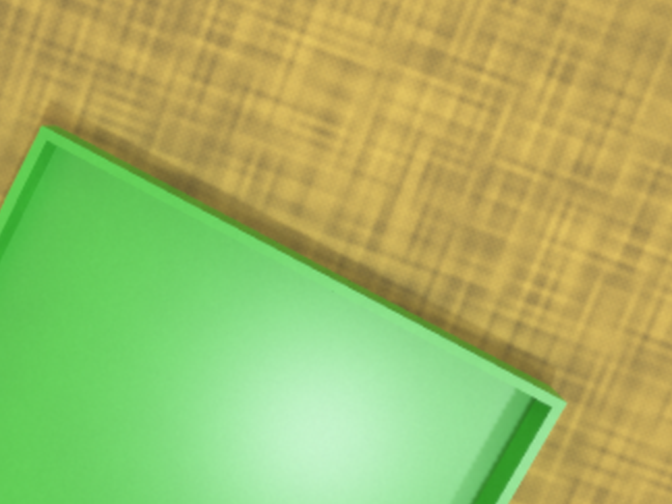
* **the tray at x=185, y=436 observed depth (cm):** 38
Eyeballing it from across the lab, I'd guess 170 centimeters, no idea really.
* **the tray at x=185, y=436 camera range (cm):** 38
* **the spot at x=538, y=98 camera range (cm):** 37
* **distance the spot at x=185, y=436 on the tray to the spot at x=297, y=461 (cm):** 5
